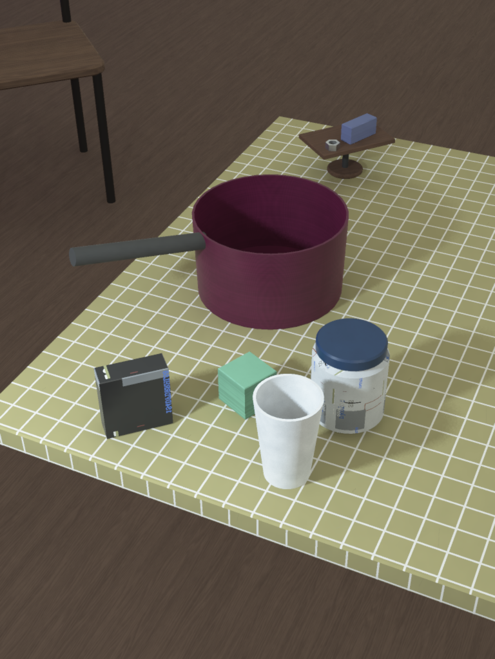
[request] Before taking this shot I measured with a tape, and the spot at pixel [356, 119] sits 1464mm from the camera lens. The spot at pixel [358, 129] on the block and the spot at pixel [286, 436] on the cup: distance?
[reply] 690mm
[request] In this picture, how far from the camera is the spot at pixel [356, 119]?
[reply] 1464mm
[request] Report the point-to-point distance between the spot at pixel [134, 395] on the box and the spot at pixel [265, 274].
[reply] 235mm
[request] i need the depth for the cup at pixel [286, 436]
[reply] 919mm
